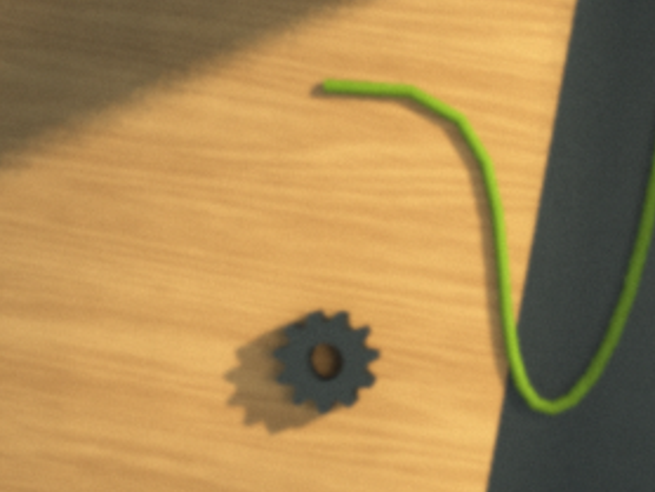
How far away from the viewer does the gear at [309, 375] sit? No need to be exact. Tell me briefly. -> The gear at [309, 375] has a depth from the camera of 13 inches.
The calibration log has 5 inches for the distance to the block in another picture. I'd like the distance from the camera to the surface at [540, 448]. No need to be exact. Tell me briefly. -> The surface at [540, 448] has a depth from the camera of 13 inches.
